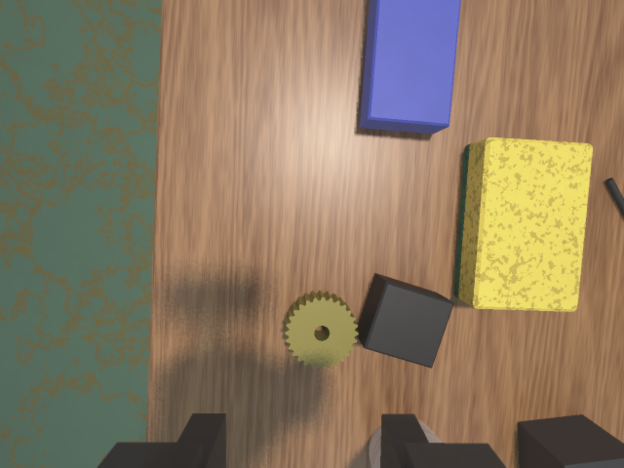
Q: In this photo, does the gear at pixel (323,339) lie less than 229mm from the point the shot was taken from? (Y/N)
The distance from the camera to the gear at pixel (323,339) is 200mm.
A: Y
